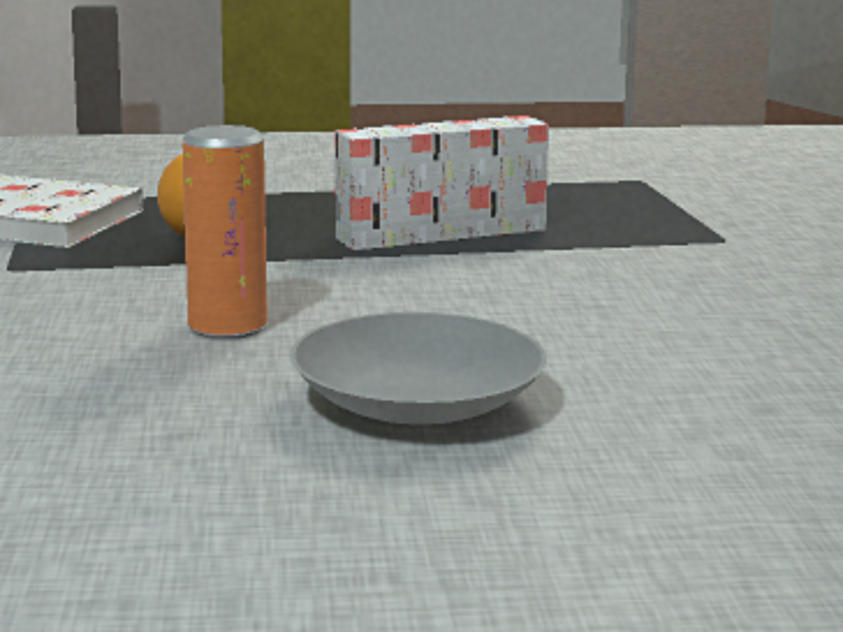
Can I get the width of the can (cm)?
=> 5.1 cm
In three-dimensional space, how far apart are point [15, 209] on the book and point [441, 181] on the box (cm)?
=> 35.2 cm
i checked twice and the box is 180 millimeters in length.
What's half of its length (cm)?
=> 9 cm
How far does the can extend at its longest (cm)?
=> 14.2 cm
